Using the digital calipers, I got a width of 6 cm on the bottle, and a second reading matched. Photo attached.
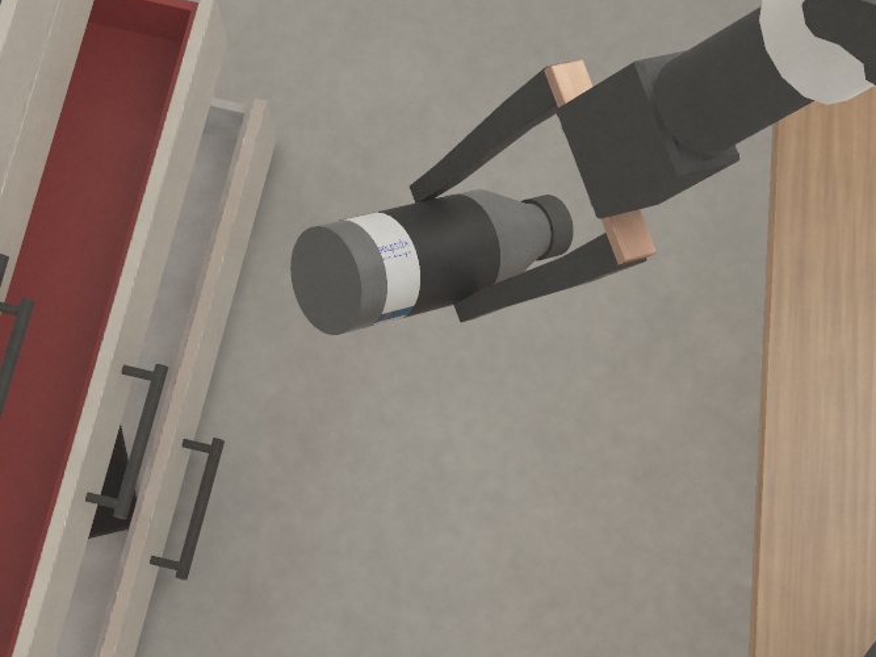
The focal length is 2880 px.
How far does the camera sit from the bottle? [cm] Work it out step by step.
Real size ≈ 6.0 cm, as given
Edges: (419, 202), (445, 307)
Size in pixels = sqrt((445 - 419)^2 + (307 - 202)^2) = 108 px
Distance from the camera = focal length * real size / size in pixels = 2880 * 6.0 / 108 = 160.0 cm
